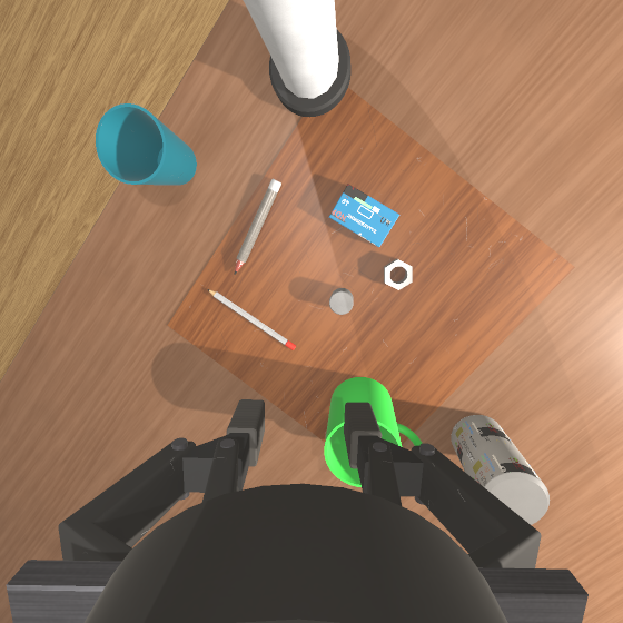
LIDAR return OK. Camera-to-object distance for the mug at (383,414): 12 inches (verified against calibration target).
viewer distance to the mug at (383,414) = 12 inches.
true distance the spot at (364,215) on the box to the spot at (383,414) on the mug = 7 inches.
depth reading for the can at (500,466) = 11 inches.
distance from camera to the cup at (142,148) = 13 inches.
